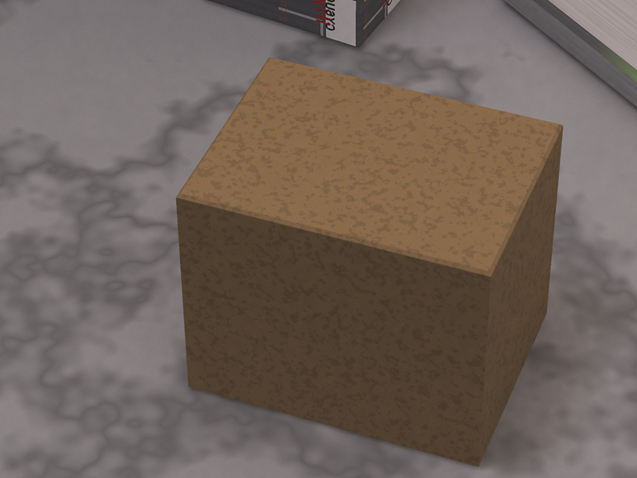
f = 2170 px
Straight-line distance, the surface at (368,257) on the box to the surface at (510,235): 1.3 inches.
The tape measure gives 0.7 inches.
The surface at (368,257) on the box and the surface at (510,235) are 0.7 inches apart.
